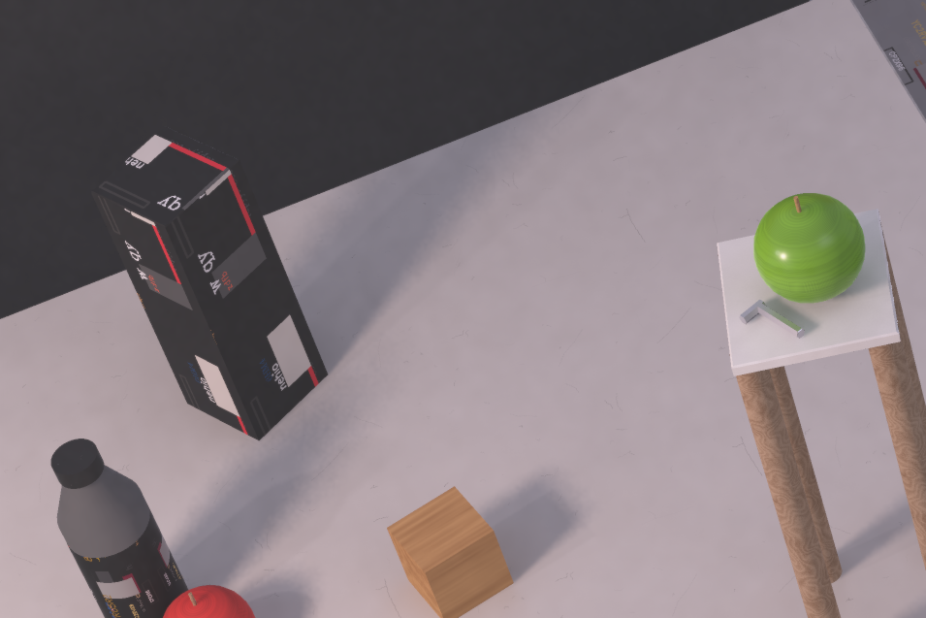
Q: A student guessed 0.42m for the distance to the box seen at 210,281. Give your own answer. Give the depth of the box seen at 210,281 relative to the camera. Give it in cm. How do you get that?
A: True span ≈ 21.4 cm
Edge pixels: (149, 141), (277, 422)
Apparent span = √((277 − 149)² + (422 − 141)²) = 309 px
Focal length ≈ 3630 px
Depth = focal length × true span ÷ apparent span = 3630 × 21.4 ÷ 309 = 251.4 cm
